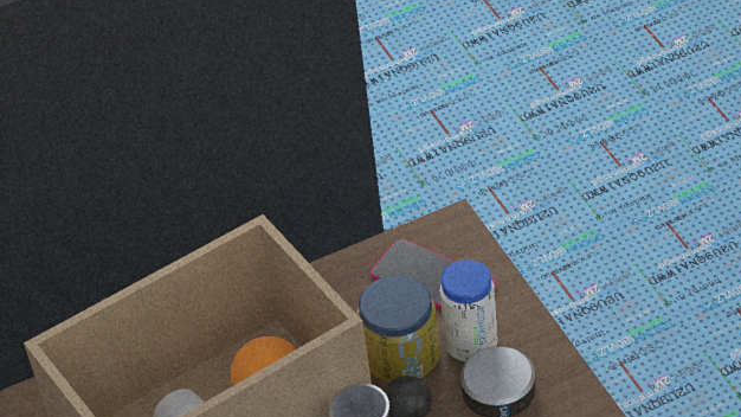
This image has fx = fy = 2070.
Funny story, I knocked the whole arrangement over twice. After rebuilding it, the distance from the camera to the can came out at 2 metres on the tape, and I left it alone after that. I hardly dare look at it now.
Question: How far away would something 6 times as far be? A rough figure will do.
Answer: 12 metres

